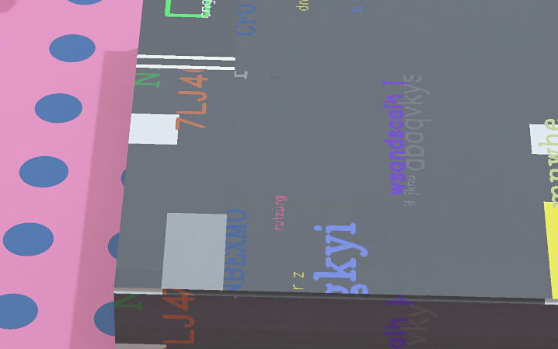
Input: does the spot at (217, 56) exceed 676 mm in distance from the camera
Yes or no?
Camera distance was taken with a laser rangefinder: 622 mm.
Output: No
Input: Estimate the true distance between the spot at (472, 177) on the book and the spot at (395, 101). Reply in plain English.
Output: 32 mm
